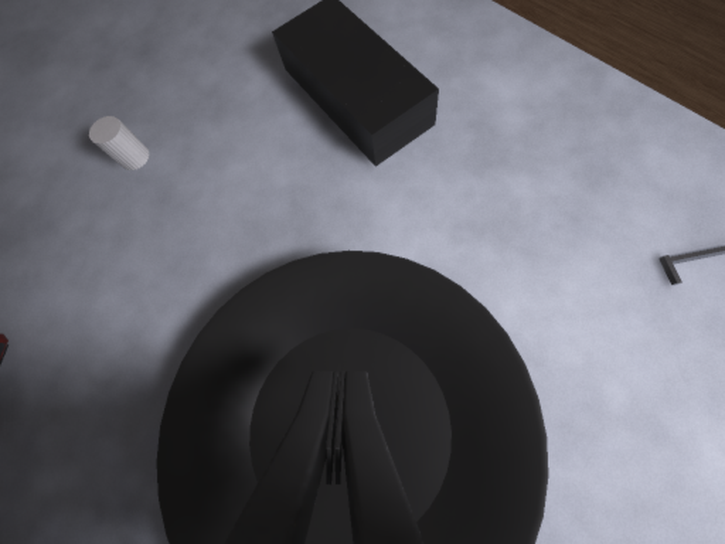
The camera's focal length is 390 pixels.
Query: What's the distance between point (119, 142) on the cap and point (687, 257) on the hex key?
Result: roughly 316 mm
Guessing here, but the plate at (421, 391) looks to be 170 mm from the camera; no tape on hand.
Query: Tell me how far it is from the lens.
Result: Its depth is about 183 mm.
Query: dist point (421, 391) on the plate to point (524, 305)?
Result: Just about 68 mm.
